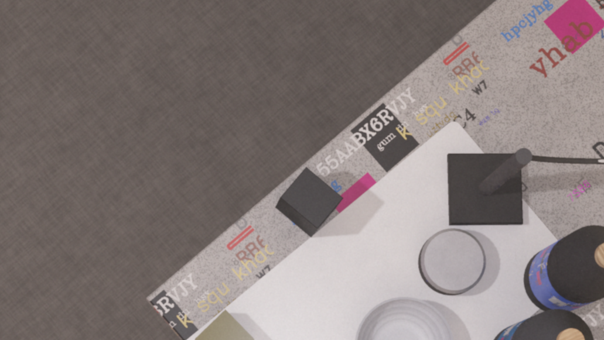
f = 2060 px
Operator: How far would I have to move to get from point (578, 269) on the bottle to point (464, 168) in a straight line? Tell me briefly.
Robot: Estimated: 0.31 metres.
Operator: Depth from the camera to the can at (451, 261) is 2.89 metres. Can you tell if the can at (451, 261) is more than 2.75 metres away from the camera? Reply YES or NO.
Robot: YES
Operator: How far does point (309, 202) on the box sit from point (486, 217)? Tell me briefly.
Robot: I get 0.28 metres.
